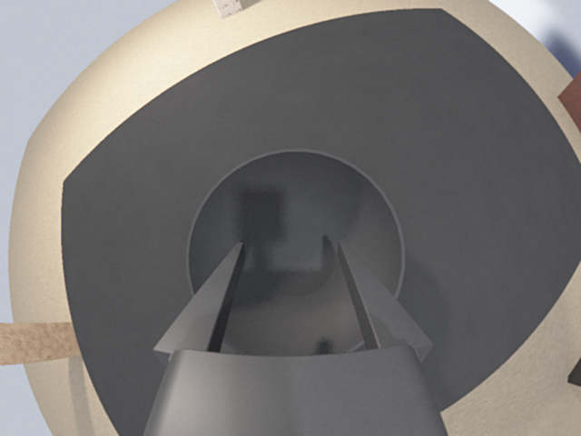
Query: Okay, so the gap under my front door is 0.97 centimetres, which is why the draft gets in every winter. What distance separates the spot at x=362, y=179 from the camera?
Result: ~18.2 centimetres
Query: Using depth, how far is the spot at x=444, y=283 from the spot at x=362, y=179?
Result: ~14.1 centimetres
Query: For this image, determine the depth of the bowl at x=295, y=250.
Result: ~22 centimetres
